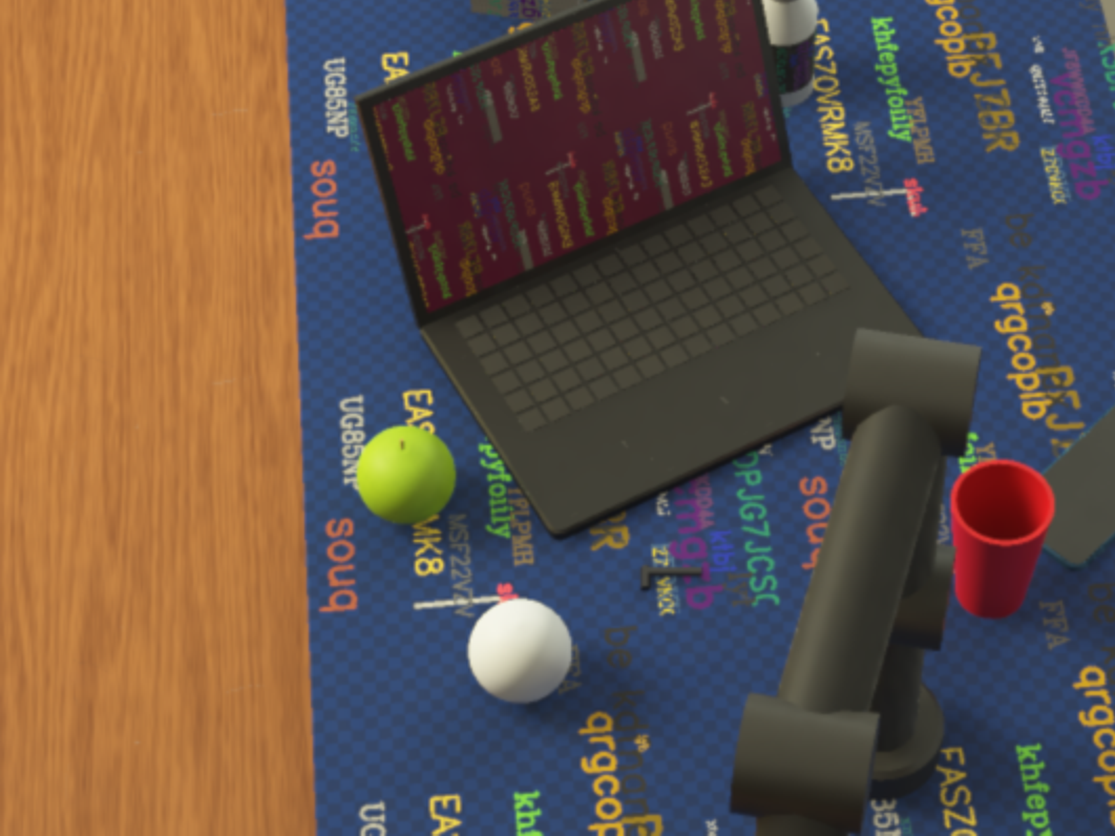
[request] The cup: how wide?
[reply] 6cm
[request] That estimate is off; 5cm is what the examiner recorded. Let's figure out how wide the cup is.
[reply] 5cm
